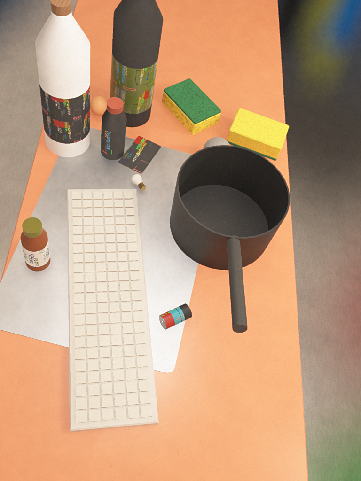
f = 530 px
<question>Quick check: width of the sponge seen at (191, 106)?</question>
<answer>8.1 cm</answer>
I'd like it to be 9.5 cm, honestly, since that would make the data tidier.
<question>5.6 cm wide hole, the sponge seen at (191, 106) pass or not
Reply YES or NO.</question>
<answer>NO</answer>
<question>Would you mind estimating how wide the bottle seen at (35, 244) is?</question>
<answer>4.1 cm</answer>
